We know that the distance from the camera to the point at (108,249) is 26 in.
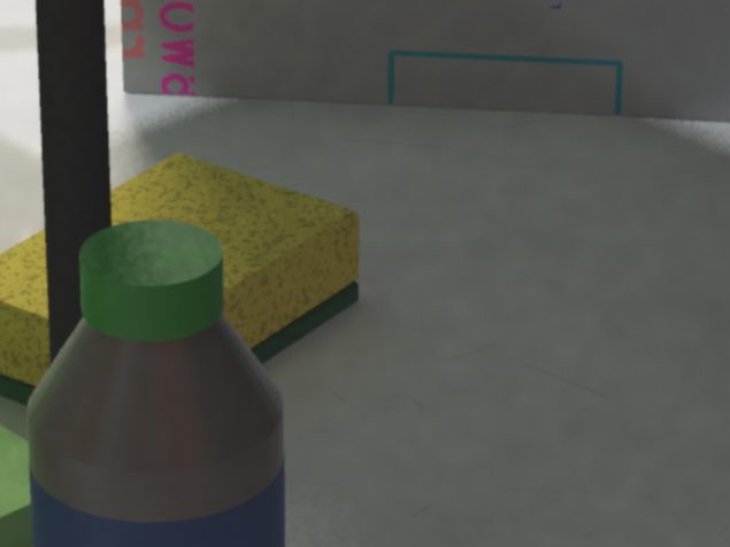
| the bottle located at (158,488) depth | 25.8 in |
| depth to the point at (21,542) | 30.1 in |
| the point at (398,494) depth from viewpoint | 31.1 in |
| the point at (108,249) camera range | 26 in |
